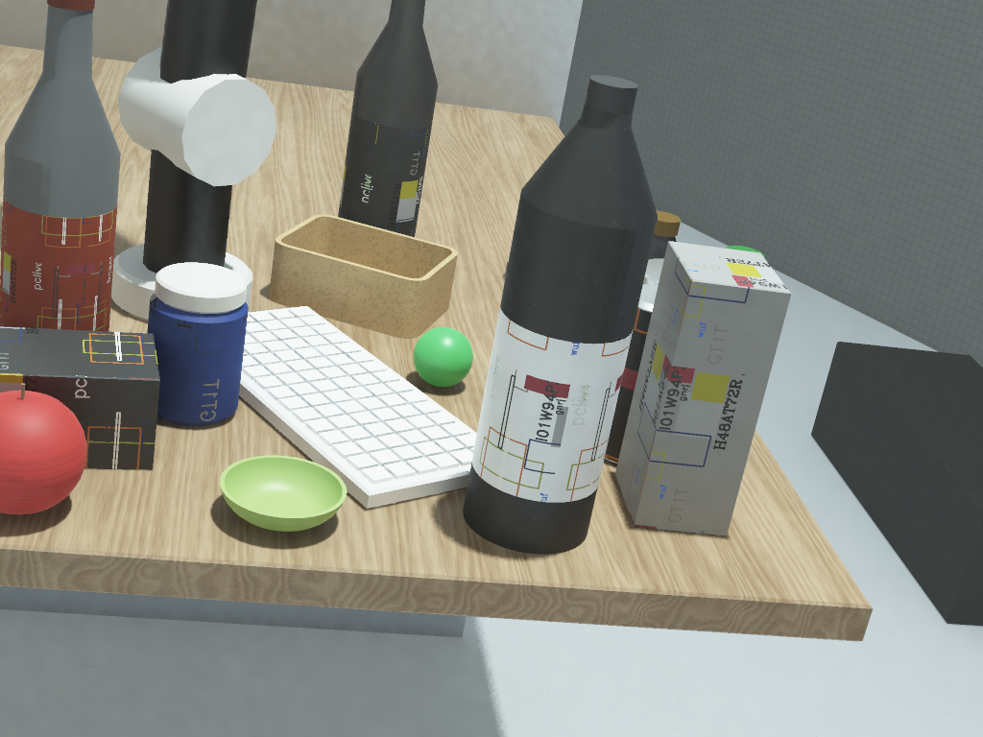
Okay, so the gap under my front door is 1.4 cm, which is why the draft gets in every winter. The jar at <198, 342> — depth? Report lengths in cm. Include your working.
True span ≈ 11.8 cm
Endpoints: (187, 426), (203, 263)
Span in the image = √((203 - 187)² + (426 - 263)²) = 164 px
Focal length ≈ 1460 px
Depth = focal length × true span / span in the image = 1460 × 11.8 / 164 = 105.0 cm
